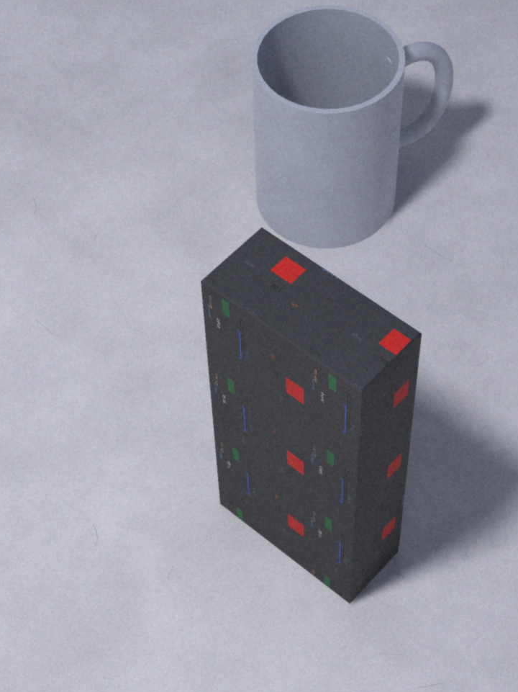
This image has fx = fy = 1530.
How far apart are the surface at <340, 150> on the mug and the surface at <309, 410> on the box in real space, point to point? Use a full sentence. Going straight from the surface at <340, 150> on the mug to the surface at <309, 410> on the box covers 8.1 inches.
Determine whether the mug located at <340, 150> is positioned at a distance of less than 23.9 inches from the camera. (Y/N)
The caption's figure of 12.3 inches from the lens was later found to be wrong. N
